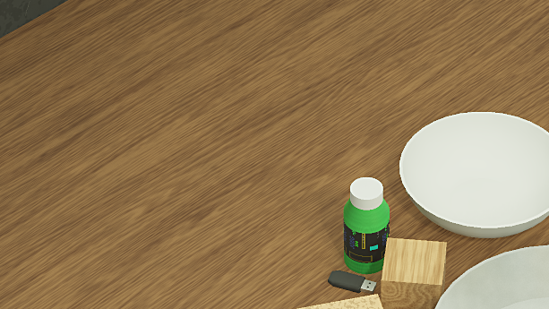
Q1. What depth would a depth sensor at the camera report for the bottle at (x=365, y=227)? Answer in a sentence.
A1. The camera is separated from the bottle at (x=365, y=227) by 1.72 m.

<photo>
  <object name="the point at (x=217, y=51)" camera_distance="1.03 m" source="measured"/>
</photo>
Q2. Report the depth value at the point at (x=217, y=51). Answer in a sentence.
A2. The depth at the point at (x=217, y=51) is 1.03 m.

